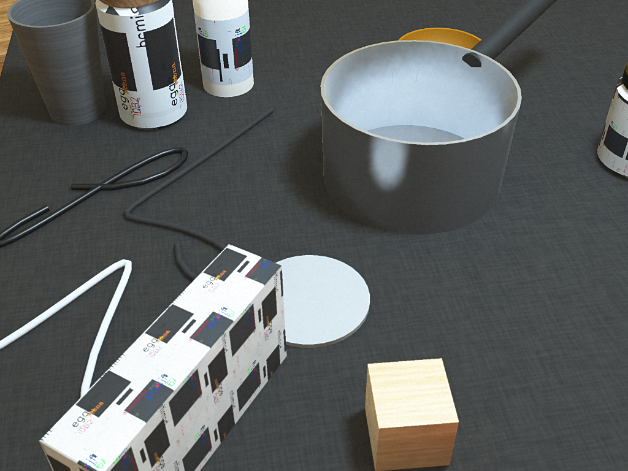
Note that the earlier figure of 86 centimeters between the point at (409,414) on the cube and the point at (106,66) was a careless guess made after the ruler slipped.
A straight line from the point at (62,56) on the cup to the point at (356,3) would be 42 centimeters long.
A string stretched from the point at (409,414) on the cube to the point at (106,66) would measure 59 centimeters.
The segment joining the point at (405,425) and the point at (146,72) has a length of 44 centimeters.
